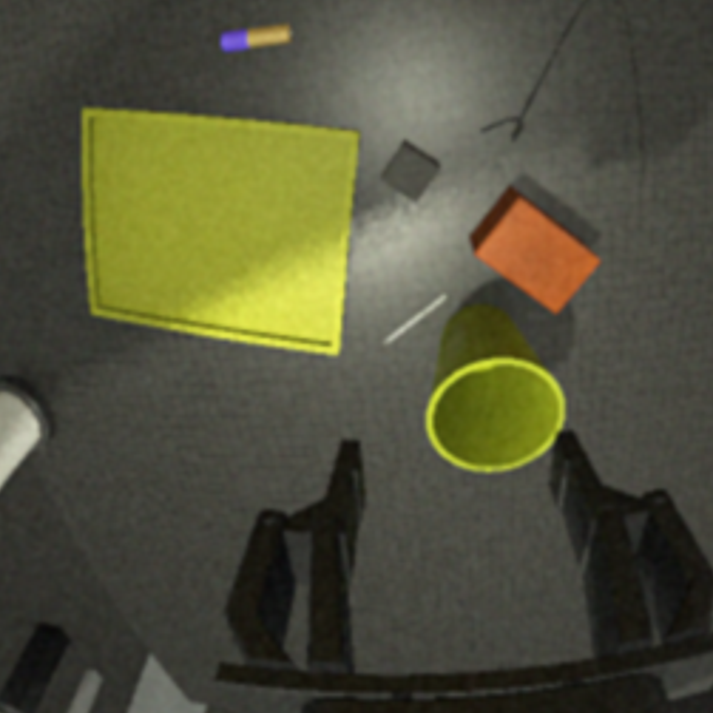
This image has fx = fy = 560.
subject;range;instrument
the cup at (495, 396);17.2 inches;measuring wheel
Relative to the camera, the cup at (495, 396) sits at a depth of 17.2 inches.
